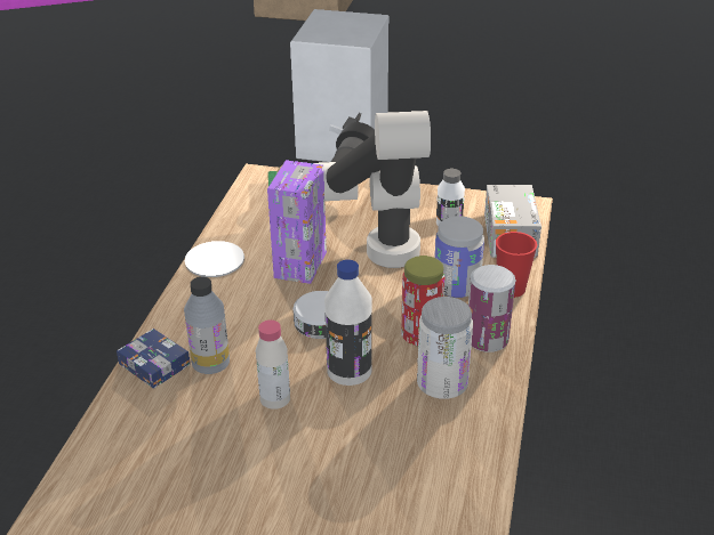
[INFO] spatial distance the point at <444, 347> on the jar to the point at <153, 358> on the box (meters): 0.43
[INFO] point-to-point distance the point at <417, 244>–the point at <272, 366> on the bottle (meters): 0.42
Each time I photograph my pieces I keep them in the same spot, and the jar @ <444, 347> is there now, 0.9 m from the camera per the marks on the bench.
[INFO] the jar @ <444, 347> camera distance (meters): 0.9
